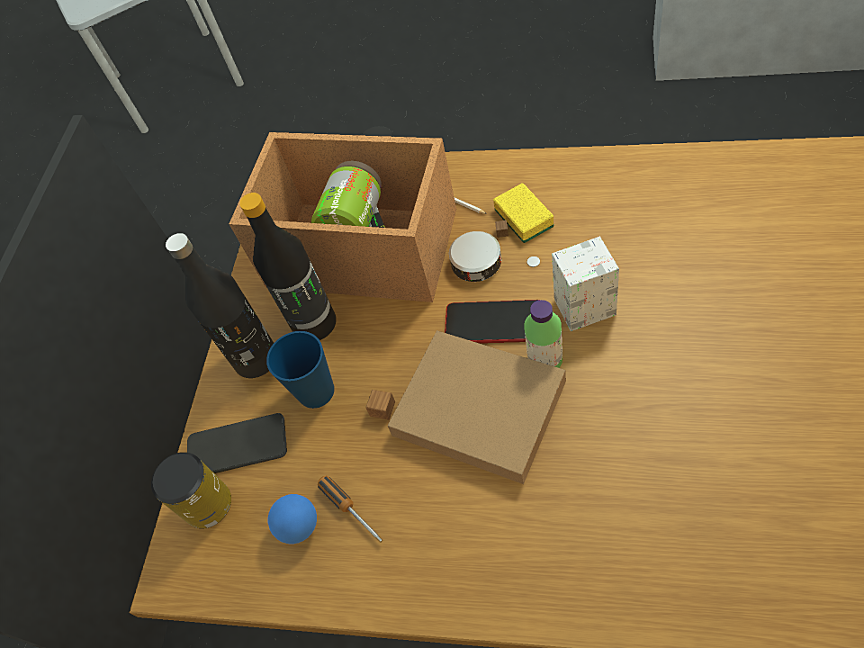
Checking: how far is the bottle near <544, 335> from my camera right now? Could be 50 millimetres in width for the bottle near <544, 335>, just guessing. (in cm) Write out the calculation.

True size ≈ 5.0 cm
Edges: (525, 335), (561, 333)
Apparent size = √((561 − 525)² + (335 − 333)²) = 36 px
Focal length ≈ 790 px
Depth = focal length × true size / apparent size = 790 × 5.0 / 36 = 109.7 cm
